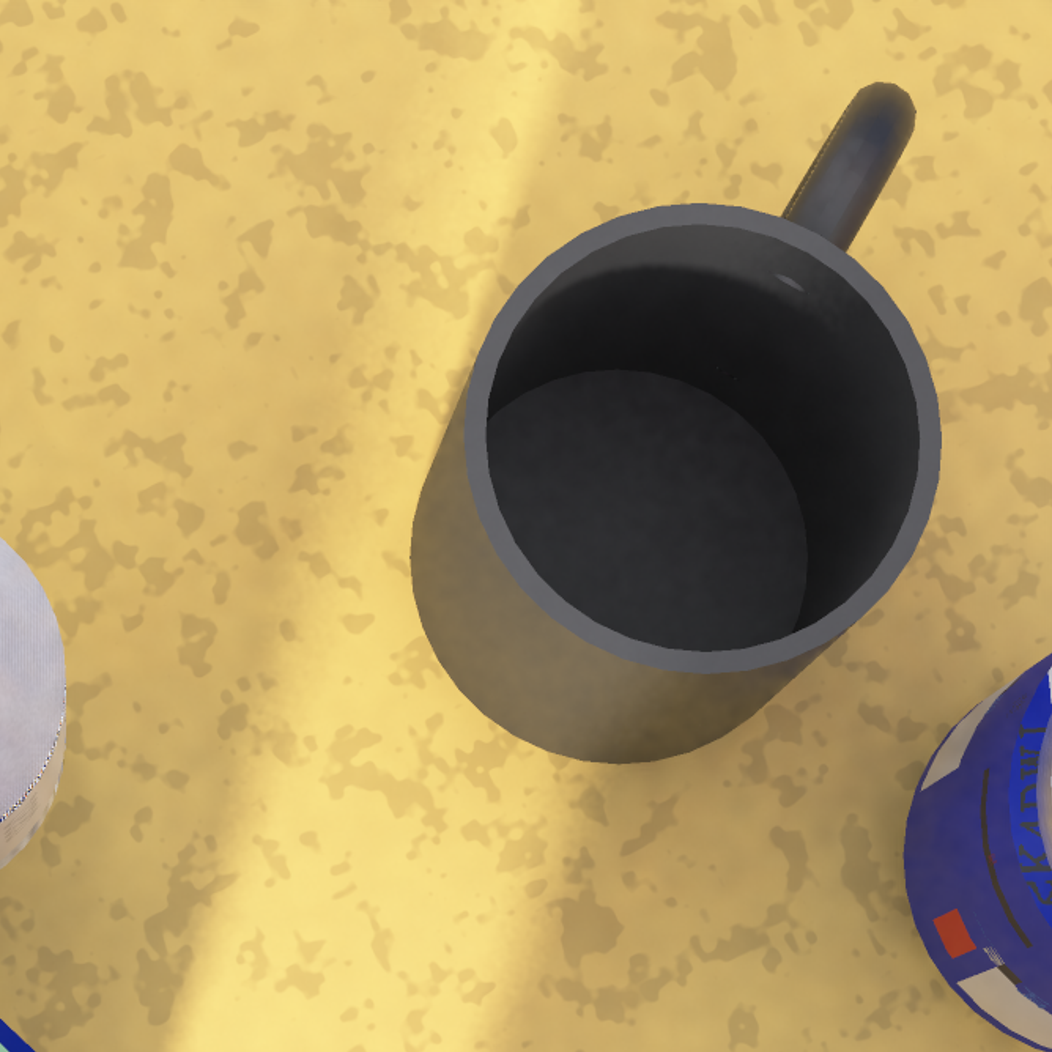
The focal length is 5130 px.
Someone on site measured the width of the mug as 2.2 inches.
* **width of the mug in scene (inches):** 2.2
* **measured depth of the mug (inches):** 26.9
